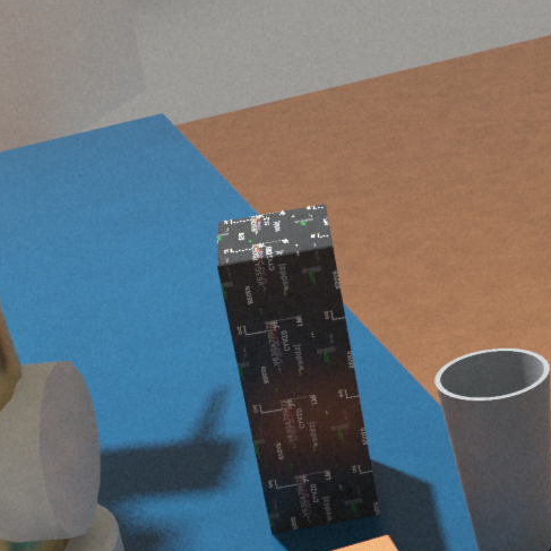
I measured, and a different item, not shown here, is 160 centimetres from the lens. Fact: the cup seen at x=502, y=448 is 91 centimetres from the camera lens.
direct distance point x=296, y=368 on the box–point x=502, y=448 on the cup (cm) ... 14.3
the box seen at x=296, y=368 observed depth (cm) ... 98.5
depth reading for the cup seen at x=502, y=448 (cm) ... 91
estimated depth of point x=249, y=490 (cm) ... 108.5
